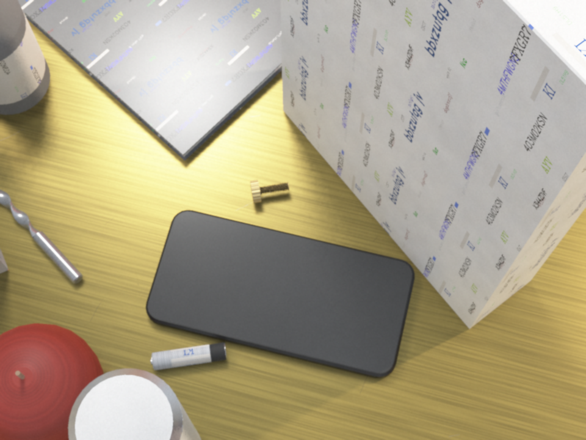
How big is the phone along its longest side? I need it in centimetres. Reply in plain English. I'd put the phone at 15.6 centimeters.
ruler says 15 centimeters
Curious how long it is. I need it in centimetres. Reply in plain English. Based on your figure, 15 centimeters.
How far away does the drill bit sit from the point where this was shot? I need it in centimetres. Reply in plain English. 60.4 centimeters.
